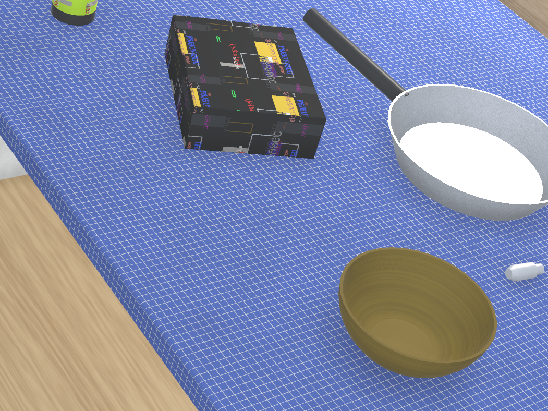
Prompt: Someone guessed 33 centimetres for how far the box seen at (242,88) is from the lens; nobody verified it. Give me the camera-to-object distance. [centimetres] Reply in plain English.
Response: I'd estimate 136 centimetres.

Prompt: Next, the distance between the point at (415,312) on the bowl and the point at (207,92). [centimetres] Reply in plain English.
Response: Around 35 centimetres, point to point.

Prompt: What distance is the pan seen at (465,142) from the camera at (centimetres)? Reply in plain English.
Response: It's about 149 centimetres away.

